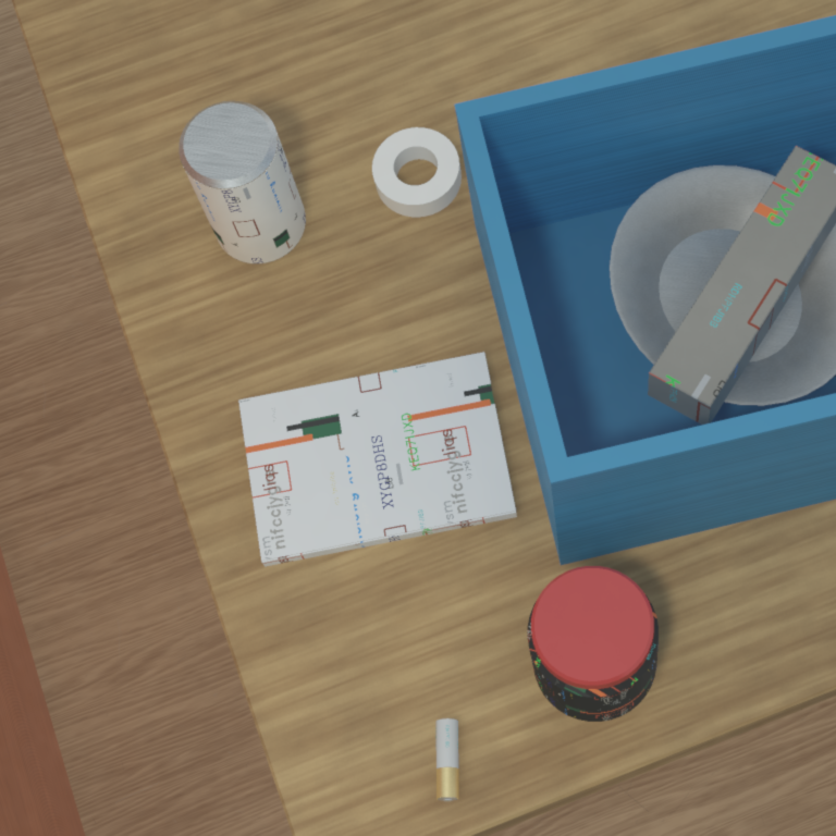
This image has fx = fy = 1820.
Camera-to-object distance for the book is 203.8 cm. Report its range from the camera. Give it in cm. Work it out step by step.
Depth = 203.8 cm (from the question)
There's nothing to calculate: the depth is 203.8 cm.
